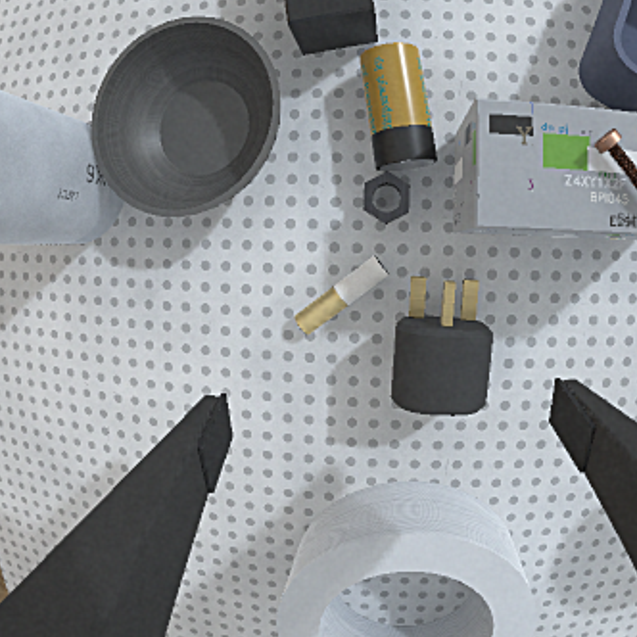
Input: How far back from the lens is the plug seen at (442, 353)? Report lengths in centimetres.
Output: around 18.2 centimeters
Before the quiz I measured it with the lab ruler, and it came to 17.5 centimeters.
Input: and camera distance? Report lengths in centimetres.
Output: 17.5 centimeters
